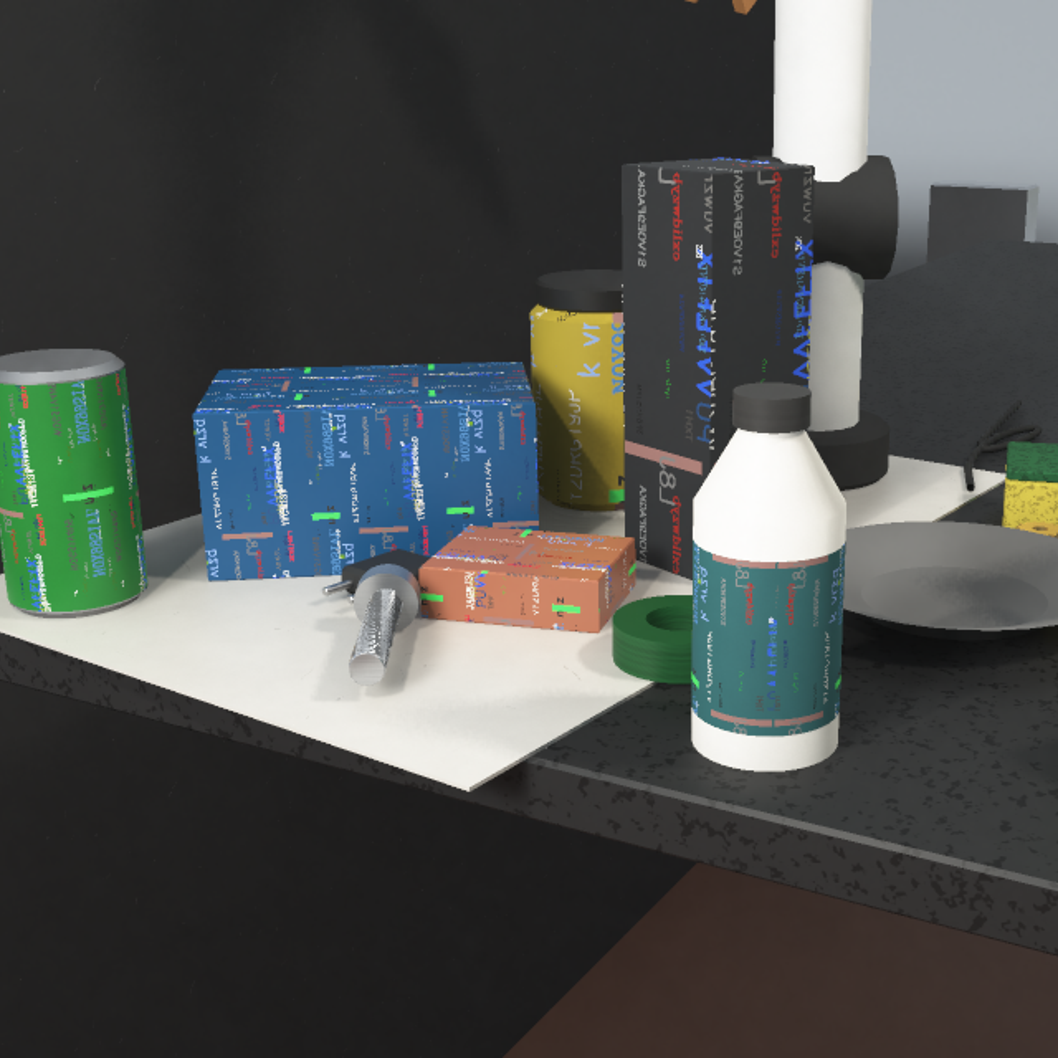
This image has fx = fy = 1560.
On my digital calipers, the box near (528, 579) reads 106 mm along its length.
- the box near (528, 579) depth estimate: 748 mm
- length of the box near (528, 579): 106 mm
